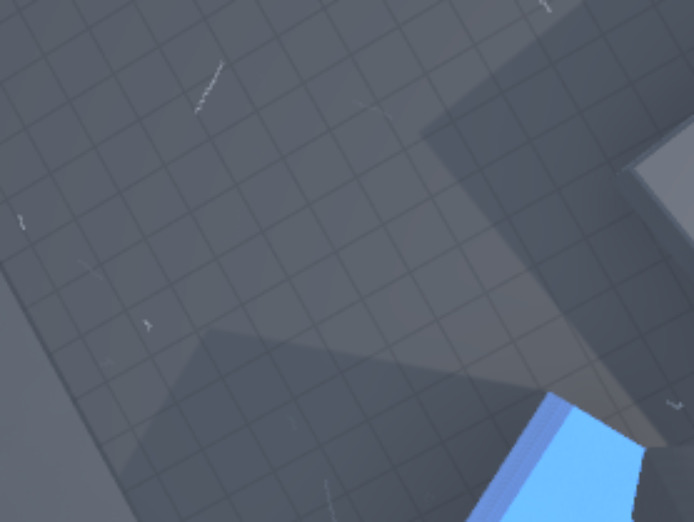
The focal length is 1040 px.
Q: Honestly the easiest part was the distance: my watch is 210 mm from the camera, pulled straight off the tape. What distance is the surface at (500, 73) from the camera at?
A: Depth: 238 mm.
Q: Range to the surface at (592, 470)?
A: 200 mm from the camera.
